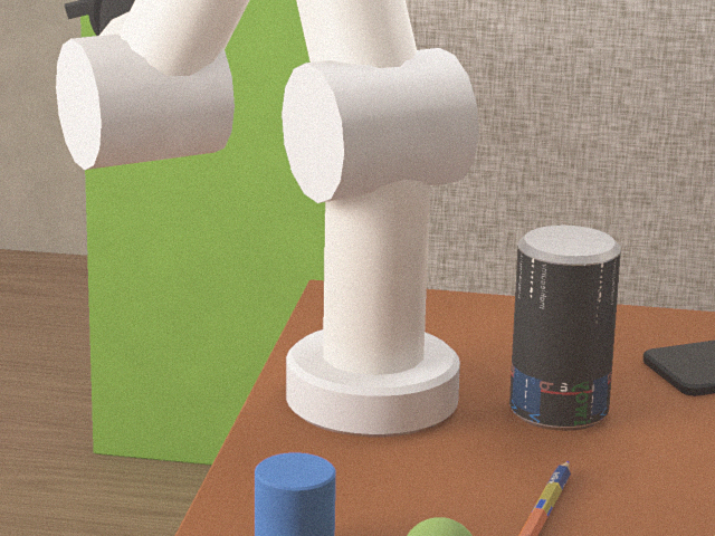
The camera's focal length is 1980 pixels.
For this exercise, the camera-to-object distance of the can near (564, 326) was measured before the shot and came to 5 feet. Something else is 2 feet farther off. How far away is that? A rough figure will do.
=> 7 feet
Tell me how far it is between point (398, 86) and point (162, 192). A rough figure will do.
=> 6 feet
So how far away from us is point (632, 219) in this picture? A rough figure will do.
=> 6 feet
